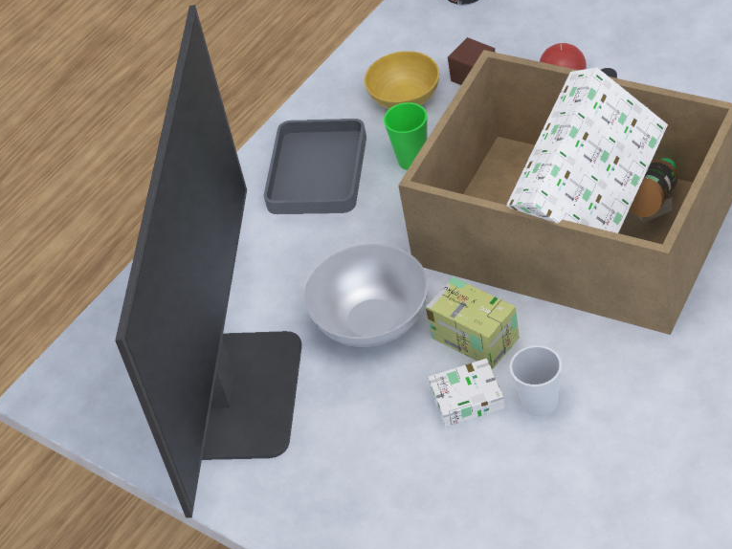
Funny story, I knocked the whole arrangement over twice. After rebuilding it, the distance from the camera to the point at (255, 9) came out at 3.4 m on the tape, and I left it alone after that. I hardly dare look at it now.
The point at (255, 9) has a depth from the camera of 3.4 m.
